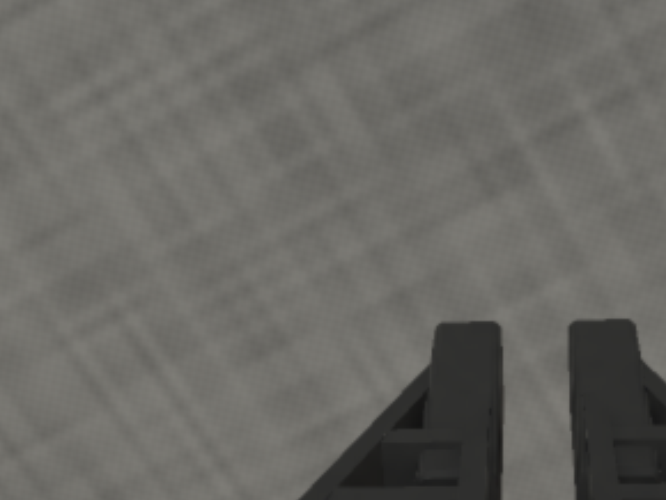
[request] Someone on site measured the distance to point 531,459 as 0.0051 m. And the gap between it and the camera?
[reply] It looks closer to 0.195 m, so I'd double-check that 0.0051 m.
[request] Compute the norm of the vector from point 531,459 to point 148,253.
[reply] Roughly 0.06 m.
